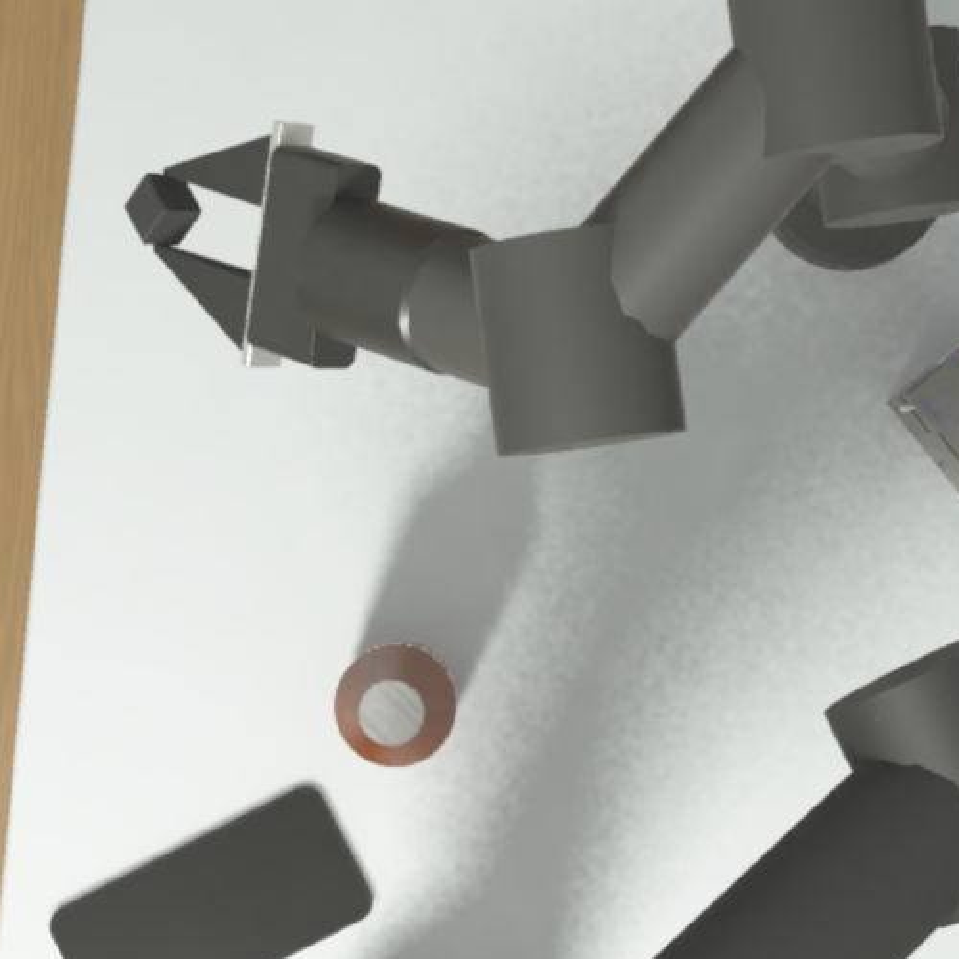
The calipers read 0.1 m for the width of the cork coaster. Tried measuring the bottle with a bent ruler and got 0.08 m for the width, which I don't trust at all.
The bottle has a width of 0.06 m.
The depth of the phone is 1.81 m.
